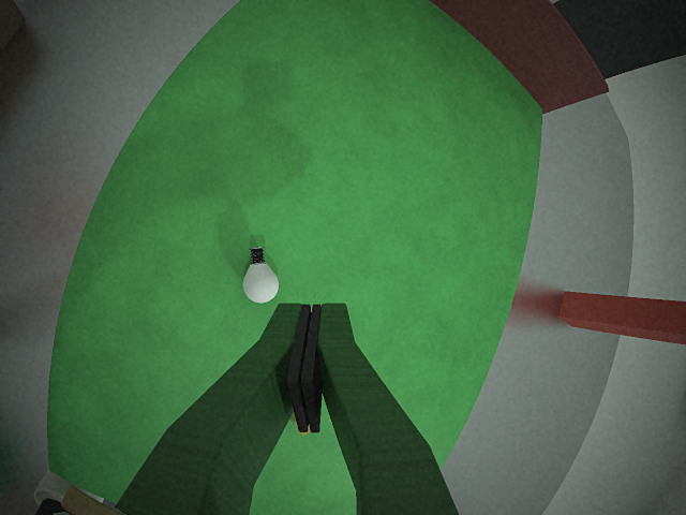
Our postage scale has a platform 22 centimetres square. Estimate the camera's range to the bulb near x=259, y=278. 22.7 centimetres.
